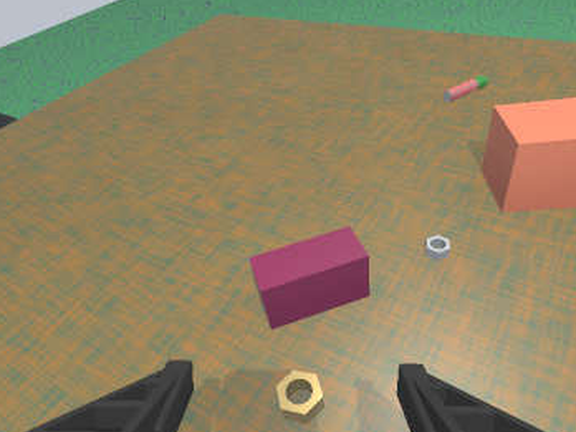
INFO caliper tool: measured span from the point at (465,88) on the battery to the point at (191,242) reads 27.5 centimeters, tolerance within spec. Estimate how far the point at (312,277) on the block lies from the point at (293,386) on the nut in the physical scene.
5.2 centimeters

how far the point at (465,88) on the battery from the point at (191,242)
27.5 centimeters

